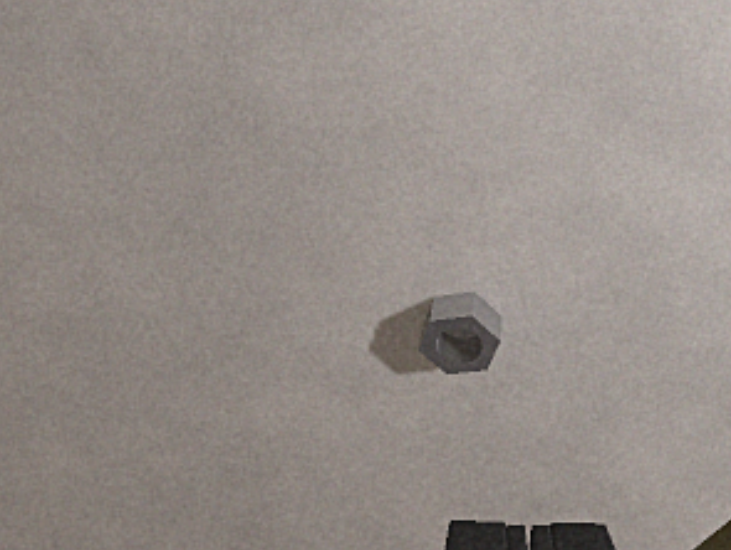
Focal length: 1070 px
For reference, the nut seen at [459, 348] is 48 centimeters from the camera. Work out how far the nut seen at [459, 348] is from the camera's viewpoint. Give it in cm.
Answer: The answer is 48 centimeters.
